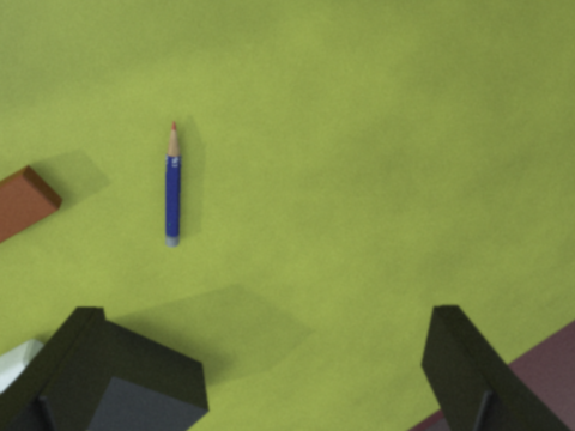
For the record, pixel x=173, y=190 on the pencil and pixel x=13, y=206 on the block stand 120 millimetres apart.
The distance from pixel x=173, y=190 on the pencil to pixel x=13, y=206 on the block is 120 millimetres.
